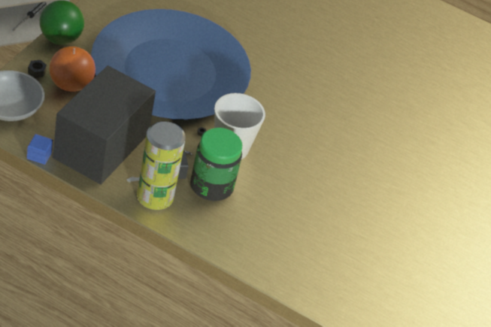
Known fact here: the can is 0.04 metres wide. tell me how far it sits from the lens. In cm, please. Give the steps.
Real size ≈ 4.0 cm (given)
Edges: (142, 162), (179, 169)
Size in the image = sqrt((179 - 142)^2 + (169 - 162)^2) = 38 px
Focal length ≈ 1200 px
Distance from the camera = focal length * real size / size in the image = 1200 * 4.0 / 38 = 126.3 cm
